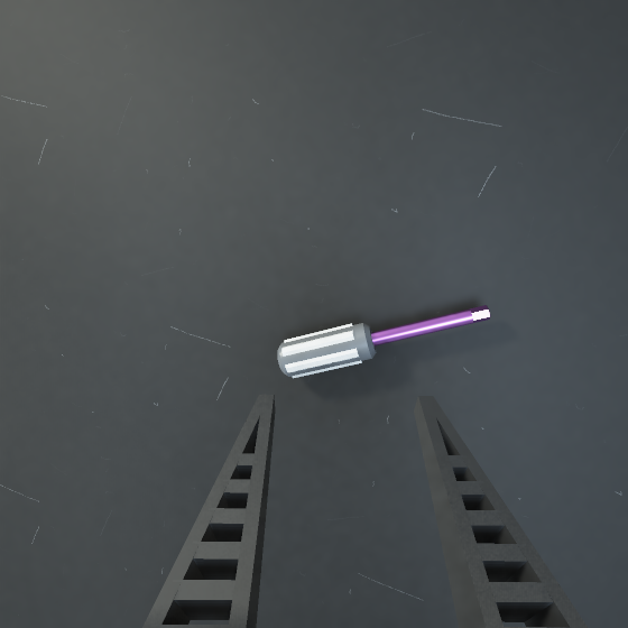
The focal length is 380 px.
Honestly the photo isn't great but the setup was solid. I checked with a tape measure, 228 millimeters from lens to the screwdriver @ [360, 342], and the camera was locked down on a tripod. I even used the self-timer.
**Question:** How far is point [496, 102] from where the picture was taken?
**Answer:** 222 millimeters

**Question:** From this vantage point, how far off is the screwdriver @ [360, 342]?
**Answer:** 228 millimeters

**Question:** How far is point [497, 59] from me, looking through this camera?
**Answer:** 220 millimeters

